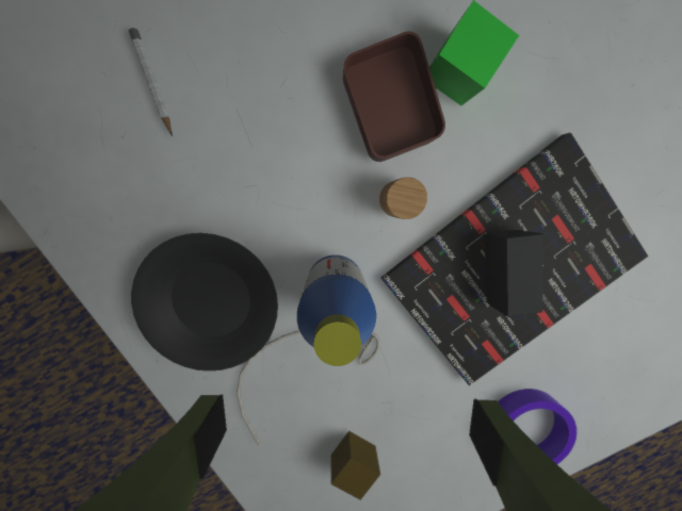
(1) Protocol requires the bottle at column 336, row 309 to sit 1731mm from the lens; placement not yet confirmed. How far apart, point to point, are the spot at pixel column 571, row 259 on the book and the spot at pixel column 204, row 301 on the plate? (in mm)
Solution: 407mm.
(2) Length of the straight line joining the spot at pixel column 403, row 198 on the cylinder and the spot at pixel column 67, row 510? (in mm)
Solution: 1858mm.
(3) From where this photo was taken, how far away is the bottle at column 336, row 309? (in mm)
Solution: 206mm.
